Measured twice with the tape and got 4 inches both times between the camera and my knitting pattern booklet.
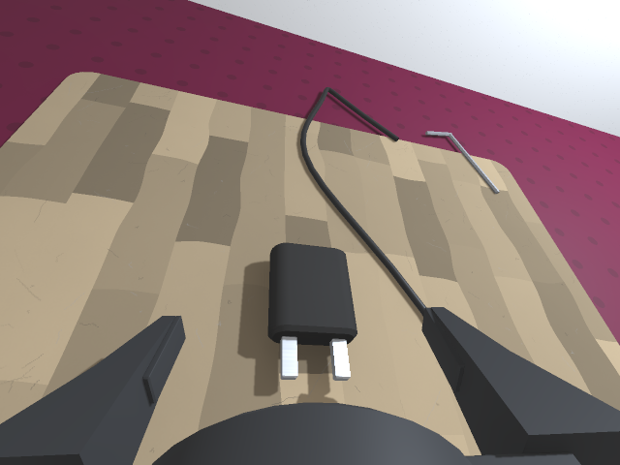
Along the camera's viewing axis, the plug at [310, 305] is 6 inches out.
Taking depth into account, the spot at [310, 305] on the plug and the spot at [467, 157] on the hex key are 9 inches apart.
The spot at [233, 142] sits 9 inches from the camera.
